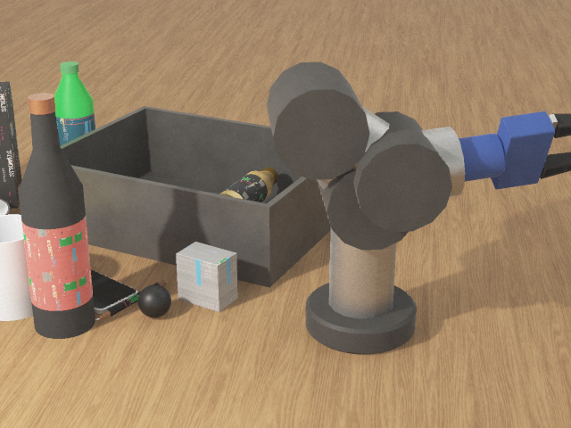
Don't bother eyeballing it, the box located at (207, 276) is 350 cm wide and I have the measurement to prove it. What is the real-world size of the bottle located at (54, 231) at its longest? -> 30.5 cm
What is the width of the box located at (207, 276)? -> That 350 cm doesn't fit this picture. I'd estimate 7.9 cm.
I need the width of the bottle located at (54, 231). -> 7.5 cm
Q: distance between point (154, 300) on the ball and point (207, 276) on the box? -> 7.5 cm
